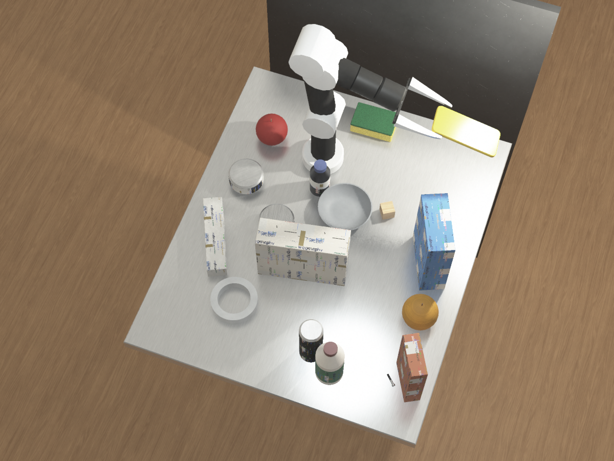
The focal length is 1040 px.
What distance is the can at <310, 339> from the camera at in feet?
about 7.3ft
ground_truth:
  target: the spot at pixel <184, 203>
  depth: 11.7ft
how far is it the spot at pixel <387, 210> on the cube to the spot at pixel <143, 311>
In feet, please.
about 2ft
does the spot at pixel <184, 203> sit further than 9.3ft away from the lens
yep
